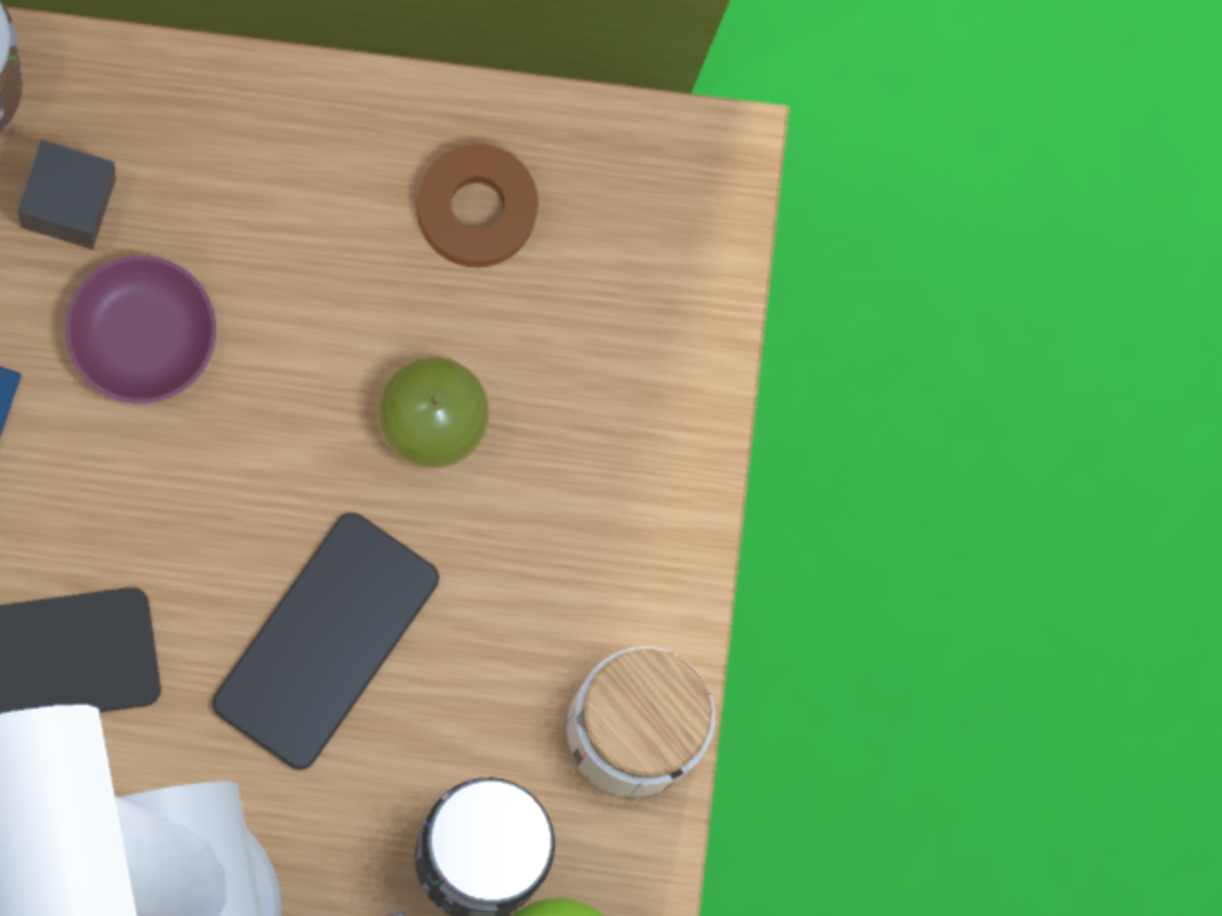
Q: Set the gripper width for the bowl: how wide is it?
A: The bowl: about 0.09 meters.
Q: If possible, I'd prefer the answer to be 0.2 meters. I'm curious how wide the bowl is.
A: 0.09 meters wide.
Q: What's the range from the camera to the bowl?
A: I'd estimate 2.77 meters.
